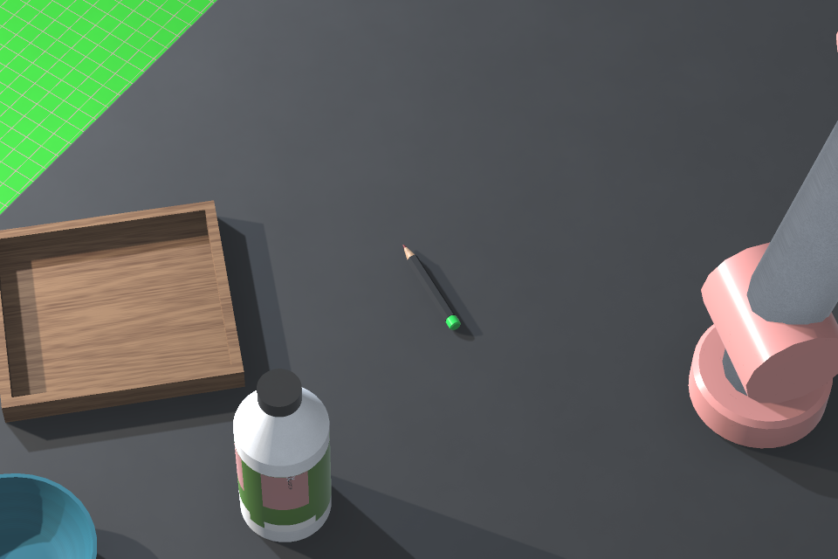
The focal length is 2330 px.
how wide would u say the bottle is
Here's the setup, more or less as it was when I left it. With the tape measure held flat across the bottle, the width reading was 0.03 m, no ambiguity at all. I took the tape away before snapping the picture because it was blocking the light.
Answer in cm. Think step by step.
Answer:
Physical size ≈ 3.0 cm (your figure)
So the width is 3.0 cm.
